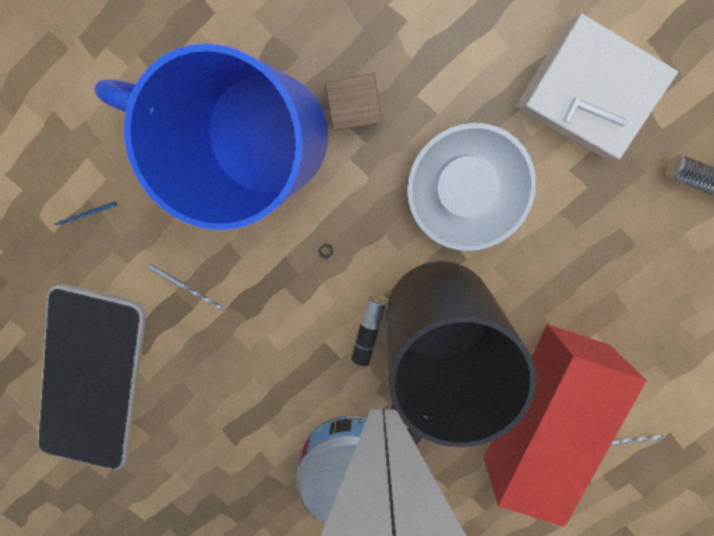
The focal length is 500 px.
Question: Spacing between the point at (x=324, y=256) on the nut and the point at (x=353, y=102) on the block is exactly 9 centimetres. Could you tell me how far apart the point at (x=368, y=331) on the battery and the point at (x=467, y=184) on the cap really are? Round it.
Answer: around 10 centimetres

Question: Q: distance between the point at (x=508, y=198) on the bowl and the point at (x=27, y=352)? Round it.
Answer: around 32 centimetres

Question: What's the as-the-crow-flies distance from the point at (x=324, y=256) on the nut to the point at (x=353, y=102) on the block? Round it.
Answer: 9 centimetres

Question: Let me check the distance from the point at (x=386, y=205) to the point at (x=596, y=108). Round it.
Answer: around 12 centimetres

